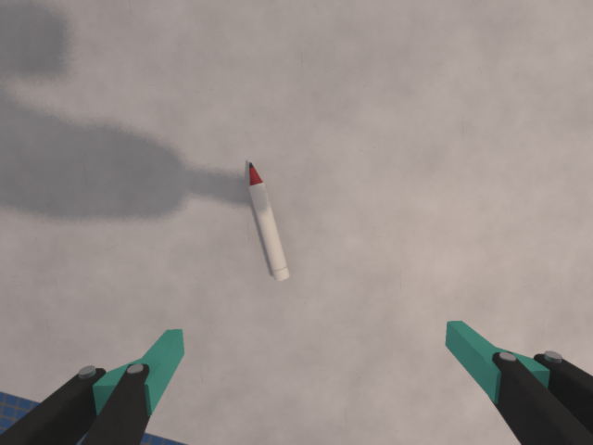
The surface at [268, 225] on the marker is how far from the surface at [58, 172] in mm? Approximately 200 millimetres
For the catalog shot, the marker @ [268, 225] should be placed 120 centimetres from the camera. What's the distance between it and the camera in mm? Approximately 297 millimetres
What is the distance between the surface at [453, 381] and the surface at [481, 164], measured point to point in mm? Approximately 224 millimetres
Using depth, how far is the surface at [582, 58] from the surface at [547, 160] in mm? Approximately 93 millimetres
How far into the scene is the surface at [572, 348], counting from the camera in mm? Approximately 337 millimetres
